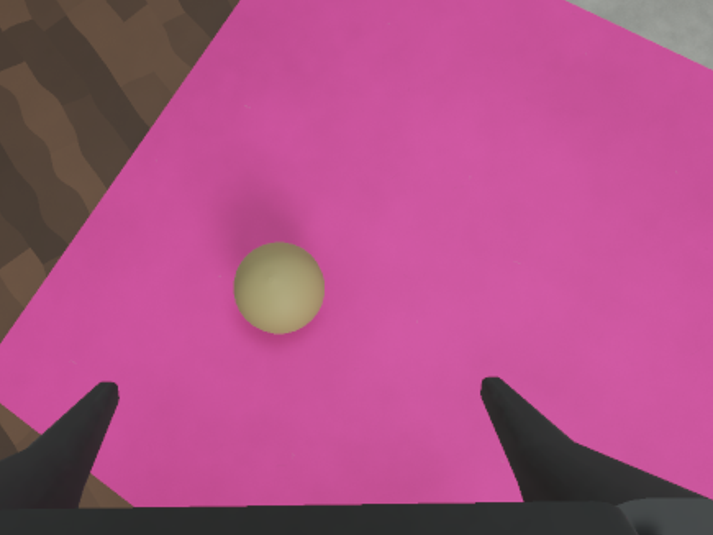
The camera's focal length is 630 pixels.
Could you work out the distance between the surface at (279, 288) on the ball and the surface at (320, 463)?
89 millimetres

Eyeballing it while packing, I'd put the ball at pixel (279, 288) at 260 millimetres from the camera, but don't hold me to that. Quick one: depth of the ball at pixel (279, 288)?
270 millimetres

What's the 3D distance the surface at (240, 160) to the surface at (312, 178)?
40 millimetres

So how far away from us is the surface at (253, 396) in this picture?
304 millimetres

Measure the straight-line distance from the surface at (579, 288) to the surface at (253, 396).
165 millimetres

